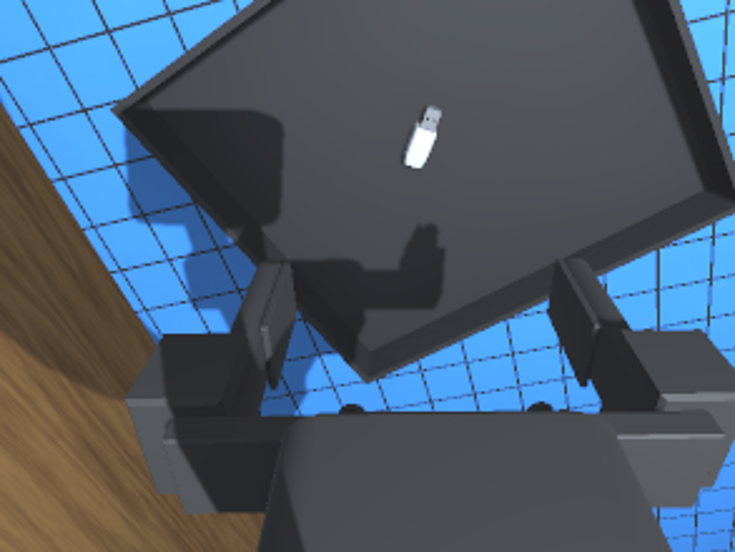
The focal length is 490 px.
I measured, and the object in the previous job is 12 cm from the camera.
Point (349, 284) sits 34 cm from the camera.
